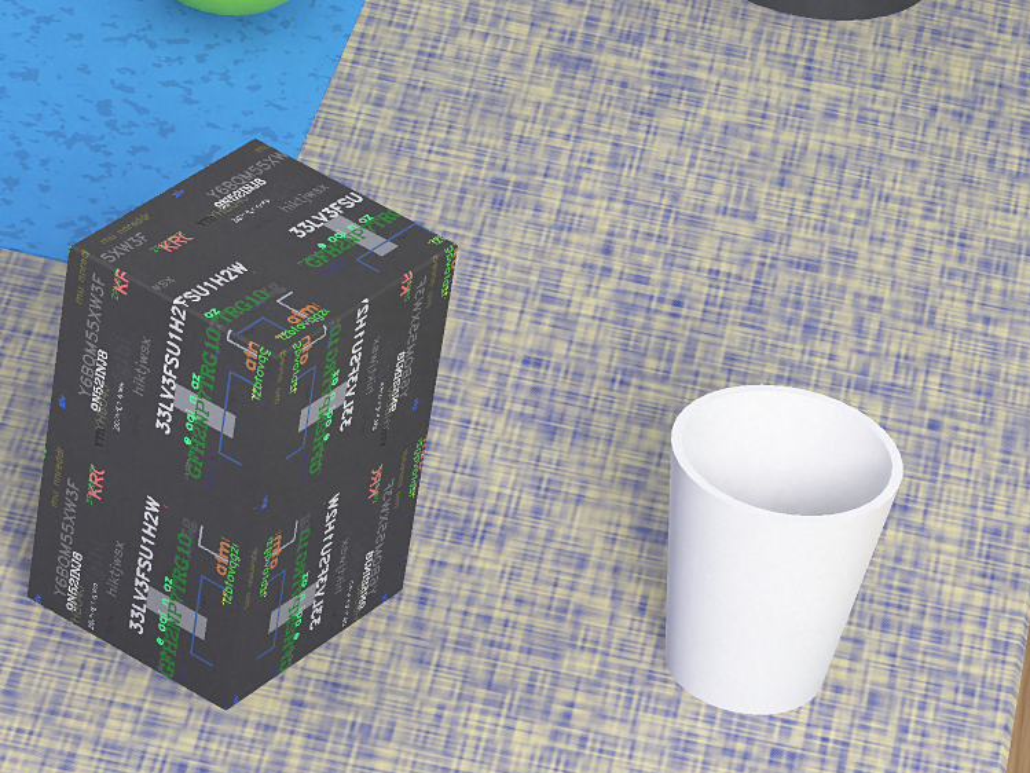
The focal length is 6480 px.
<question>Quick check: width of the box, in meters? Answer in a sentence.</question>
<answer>My estimate is 0.11 metres.</answer>
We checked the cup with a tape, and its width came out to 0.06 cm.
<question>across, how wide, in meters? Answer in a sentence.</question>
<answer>It looks closer to 0.06 metres, so I'd double-check that 0.06 cm.</answer>
